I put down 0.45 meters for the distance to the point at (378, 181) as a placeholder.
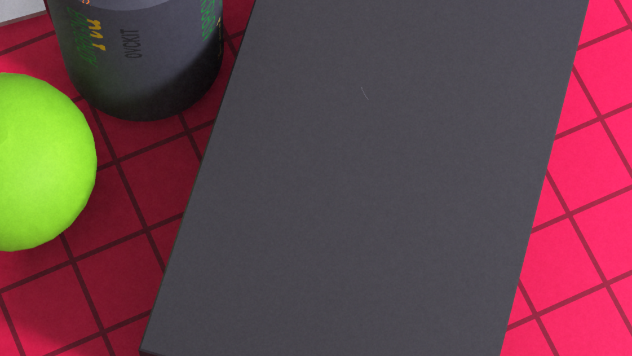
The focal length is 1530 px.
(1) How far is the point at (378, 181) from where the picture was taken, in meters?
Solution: It's 0.613 meters away.
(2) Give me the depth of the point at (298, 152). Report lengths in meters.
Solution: It's 0.616 meters away.
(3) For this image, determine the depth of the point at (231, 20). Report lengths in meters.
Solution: The camera is 0.71 meters from the point at (231, 20).
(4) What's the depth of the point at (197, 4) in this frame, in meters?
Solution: Roughly 0.6 meters.
